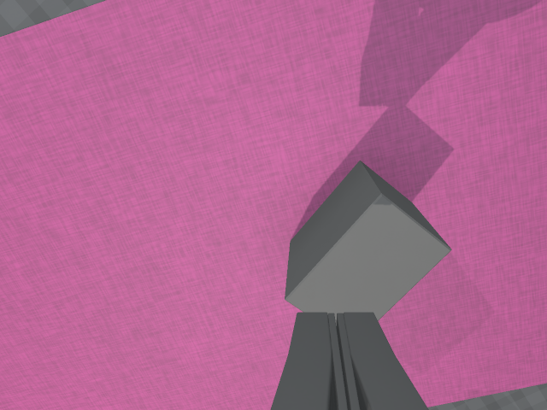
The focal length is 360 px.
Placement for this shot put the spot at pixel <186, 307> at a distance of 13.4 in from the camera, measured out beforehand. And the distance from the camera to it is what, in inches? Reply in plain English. It's 13.4 in, as stated.
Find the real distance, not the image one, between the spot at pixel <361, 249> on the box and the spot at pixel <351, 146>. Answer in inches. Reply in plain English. 3.9 in
